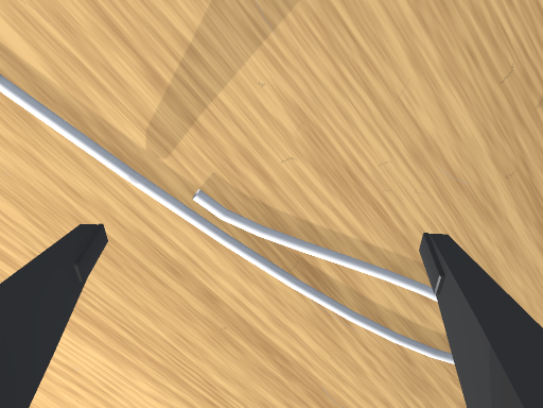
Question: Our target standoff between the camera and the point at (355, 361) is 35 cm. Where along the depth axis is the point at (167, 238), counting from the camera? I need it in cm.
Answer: 17.1 cm

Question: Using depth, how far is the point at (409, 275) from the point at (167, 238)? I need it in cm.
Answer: 10.4 cm

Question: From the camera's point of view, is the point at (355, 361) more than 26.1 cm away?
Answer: No

